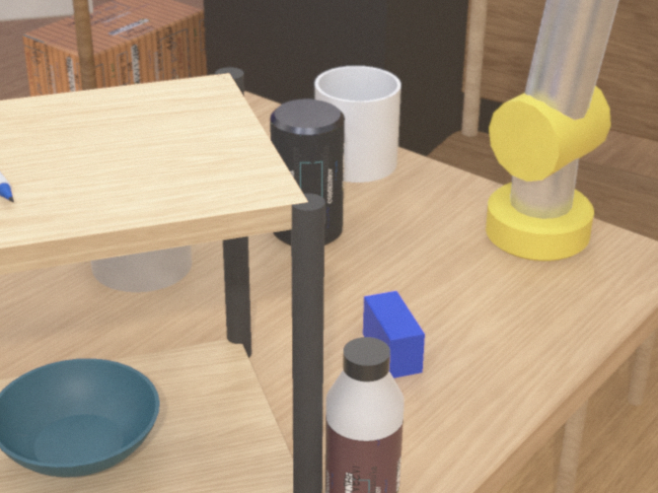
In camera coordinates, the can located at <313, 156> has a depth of 1.071m.
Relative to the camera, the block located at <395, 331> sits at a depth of 0.951m.
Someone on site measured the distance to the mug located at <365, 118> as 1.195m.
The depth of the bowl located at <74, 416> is 0.891m.
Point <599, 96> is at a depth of 1.082m.
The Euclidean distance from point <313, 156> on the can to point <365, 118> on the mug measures 0.14m.
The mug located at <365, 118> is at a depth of 1.195m.
